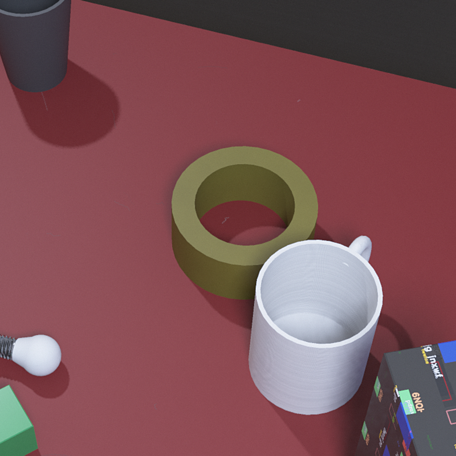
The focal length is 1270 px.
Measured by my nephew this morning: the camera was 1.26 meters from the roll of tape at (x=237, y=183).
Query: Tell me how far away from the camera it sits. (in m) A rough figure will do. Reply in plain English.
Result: Depth: 1.26 meters.
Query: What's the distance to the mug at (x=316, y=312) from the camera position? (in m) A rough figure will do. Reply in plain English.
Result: It's 1.2 meters away.
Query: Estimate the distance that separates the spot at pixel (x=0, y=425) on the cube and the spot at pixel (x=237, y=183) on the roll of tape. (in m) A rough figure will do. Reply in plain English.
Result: It comes to 0.35 meters.
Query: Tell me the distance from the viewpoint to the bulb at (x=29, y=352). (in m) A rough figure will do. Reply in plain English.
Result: The camera is 1.14 meters from the bulb at (x=29, y=352).
